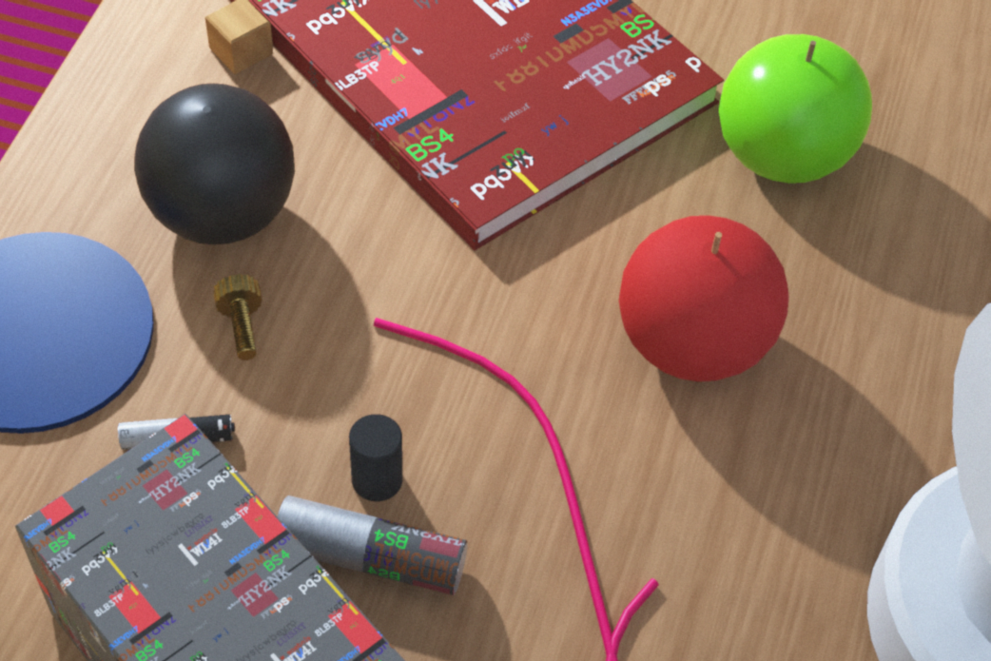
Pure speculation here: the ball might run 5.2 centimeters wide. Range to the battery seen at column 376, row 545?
About 61.4 centimeters.

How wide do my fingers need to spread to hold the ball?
About 6.5 centimeters.

